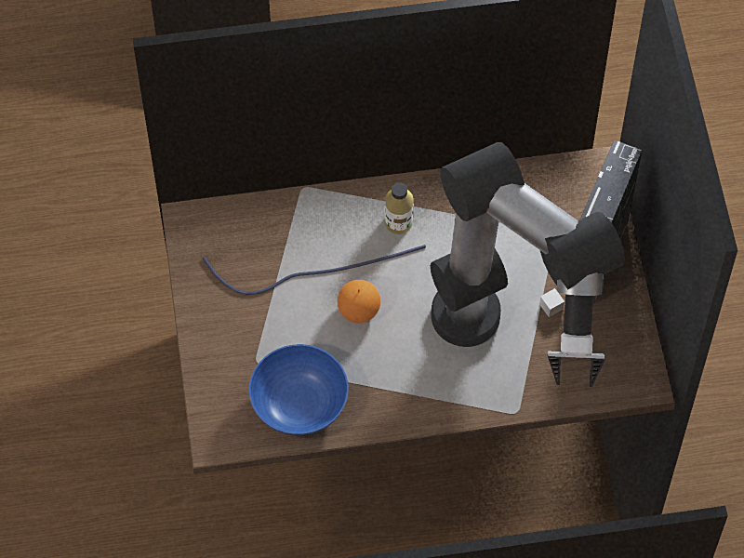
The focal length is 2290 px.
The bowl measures 0.18 metres across.
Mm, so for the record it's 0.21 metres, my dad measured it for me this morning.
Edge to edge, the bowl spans 0.21 metres.
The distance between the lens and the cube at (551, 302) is 5 metres.
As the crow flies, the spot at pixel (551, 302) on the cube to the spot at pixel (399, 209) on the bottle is 0.39 metres.
